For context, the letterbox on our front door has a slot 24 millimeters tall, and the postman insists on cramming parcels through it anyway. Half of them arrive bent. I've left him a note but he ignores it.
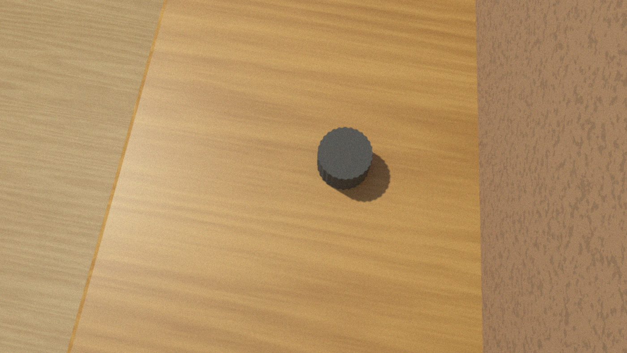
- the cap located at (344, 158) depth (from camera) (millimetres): 199
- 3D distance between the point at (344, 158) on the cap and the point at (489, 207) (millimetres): 47
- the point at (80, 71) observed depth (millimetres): 1003
